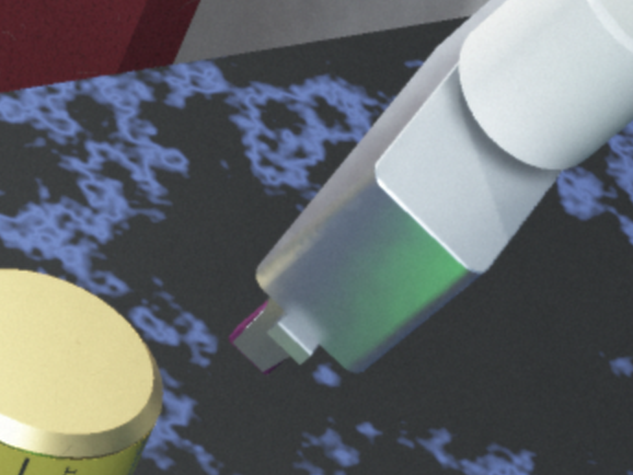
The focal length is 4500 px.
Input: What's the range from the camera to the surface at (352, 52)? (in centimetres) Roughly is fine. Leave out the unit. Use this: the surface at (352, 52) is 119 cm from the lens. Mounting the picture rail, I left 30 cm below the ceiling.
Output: 119
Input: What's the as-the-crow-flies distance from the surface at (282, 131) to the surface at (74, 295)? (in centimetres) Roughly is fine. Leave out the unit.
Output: 24
